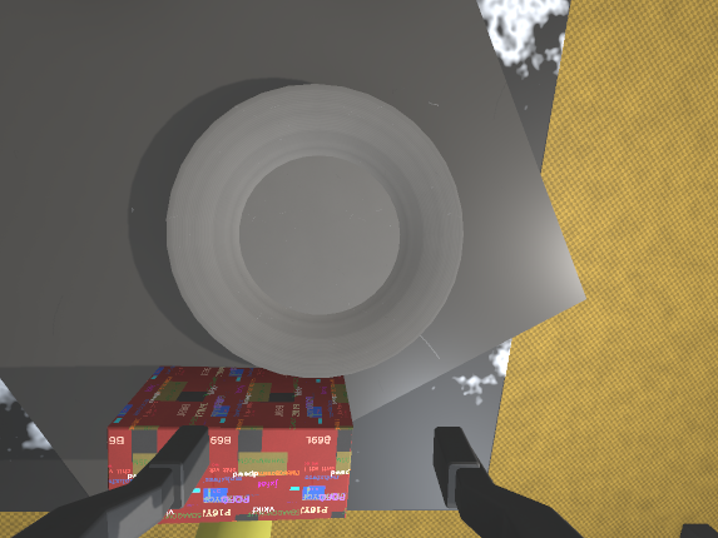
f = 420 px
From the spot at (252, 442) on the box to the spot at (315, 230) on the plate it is 13.3 centimetres.
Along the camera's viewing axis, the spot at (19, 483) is 29.4 centimetres out.
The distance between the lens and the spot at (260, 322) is 28.2 centimetres.
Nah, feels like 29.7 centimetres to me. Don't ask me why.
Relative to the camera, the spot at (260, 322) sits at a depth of 28.2 centimetres.
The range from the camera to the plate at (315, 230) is 28.2 centimetres.
